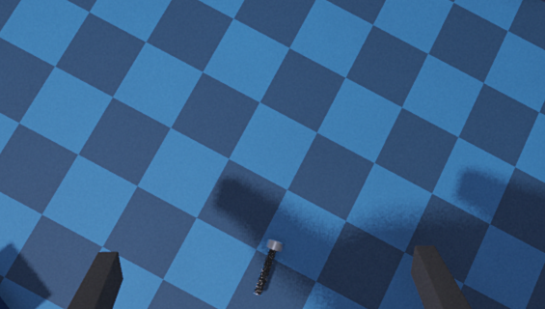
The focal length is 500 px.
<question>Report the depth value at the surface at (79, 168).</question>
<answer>Roughly 8 in.</answer>
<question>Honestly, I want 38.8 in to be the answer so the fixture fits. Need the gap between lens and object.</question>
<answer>Roughly 8 in.</answer>
